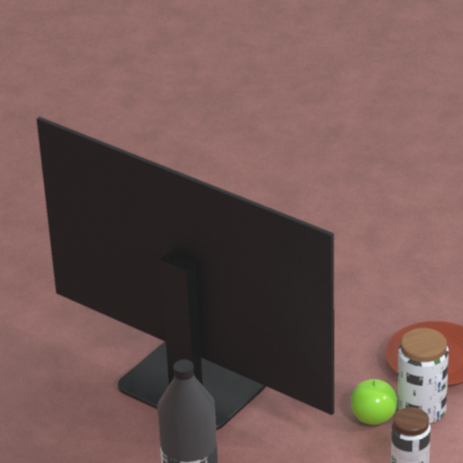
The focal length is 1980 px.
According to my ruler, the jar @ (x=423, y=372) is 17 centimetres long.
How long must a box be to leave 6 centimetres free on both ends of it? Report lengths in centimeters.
That would be 29 centimetres.

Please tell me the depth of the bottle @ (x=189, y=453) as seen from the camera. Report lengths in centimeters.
Seen from the camera, the bottle @ (x=189, y=453) lies at a depth of 378 centimetres.

